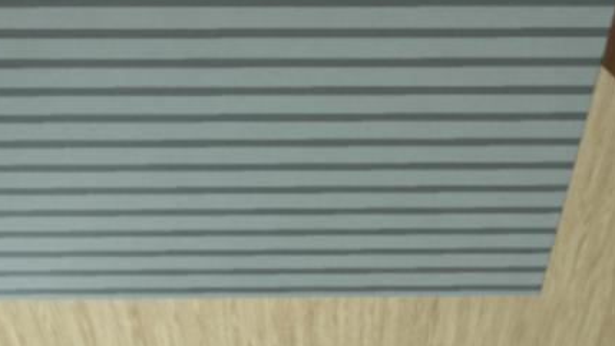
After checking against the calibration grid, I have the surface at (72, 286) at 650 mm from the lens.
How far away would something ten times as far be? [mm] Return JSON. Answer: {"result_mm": 6500}
